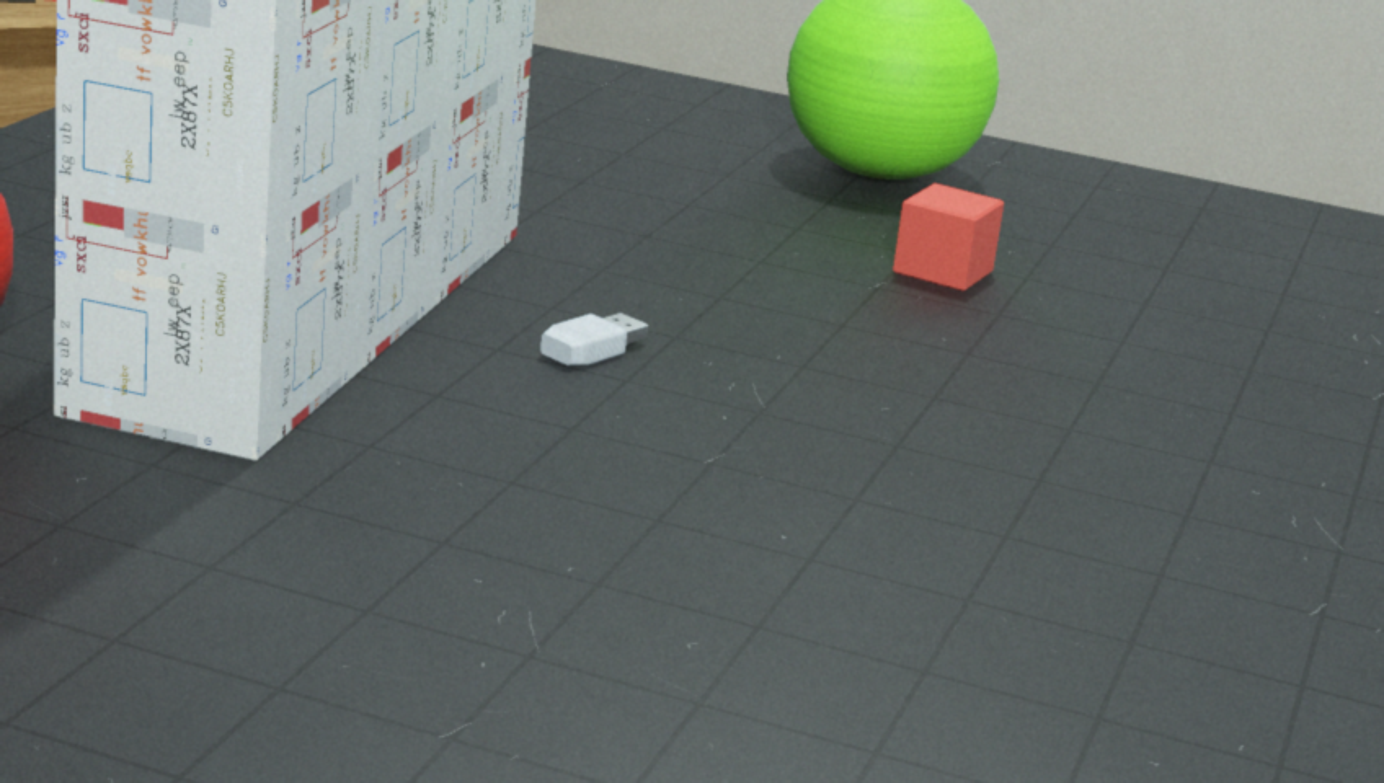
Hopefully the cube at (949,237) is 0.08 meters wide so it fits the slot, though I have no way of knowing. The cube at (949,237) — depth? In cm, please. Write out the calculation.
Actual span ≈ 3.4 cm
Opposite edges: (900, 229), (995, 245)
Span in the image = sqrt((995 - 900)^2 + (245 - 229)^2) = 96 px
Focal length ≈ 2430 px
Depth = focal length * actual span / span in the image = 2430 * 3.4 / 96 = 86.1 cm
